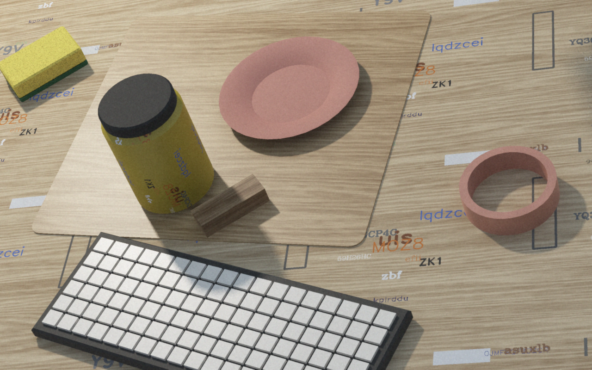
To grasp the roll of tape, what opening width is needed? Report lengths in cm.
approx. 9 centimeters

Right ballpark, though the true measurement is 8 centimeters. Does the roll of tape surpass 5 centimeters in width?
yes

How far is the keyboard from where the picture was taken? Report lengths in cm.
approx. 115 centimeters

